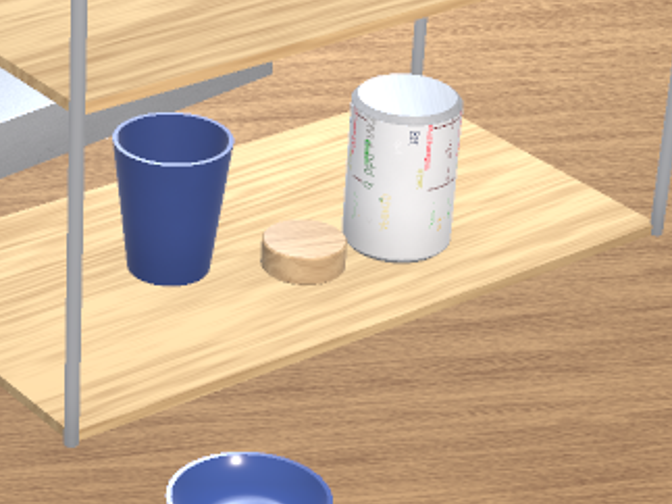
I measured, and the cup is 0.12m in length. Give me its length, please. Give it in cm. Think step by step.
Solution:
Actual size = 12.0 cm (from the question)
No estimate is needed, so the answer is 12.0 cm.
